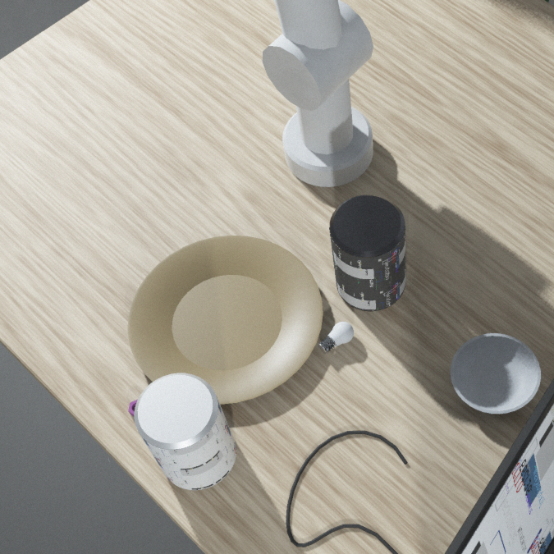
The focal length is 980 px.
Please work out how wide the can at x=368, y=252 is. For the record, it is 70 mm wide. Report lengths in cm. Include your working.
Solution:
Actual size = 7.0 cm (as stated)
Answer: 7.0 cm
